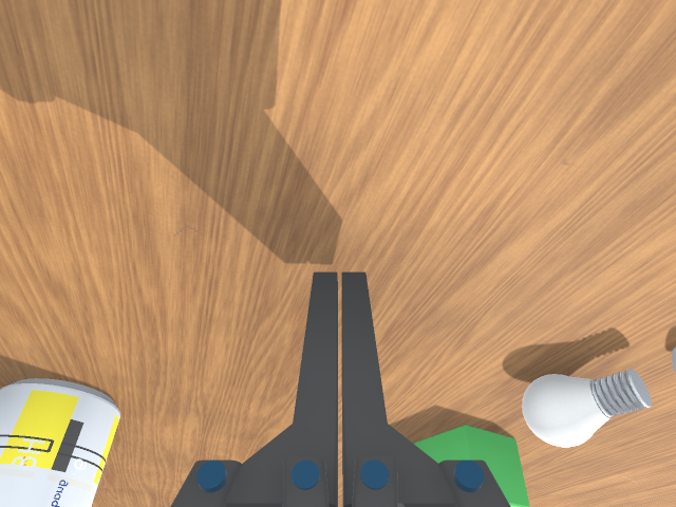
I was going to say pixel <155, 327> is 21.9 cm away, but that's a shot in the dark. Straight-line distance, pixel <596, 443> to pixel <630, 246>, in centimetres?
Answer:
Roughly 18 cm
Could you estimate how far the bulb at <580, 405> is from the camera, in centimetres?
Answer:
Roughly 16.3 cm
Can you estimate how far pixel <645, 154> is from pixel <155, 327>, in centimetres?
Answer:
Roughly 15.3 cm
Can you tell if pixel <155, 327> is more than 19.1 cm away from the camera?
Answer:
No
